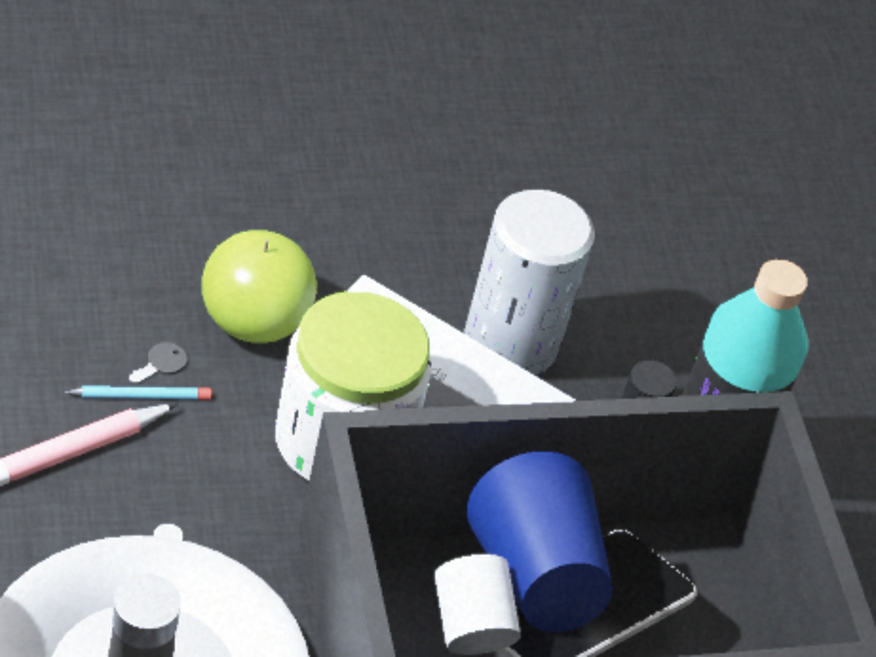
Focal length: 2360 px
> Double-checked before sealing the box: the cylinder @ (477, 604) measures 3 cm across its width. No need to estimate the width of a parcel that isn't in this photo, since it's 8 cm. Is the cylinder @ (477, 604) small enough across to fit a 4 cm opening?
Yes.
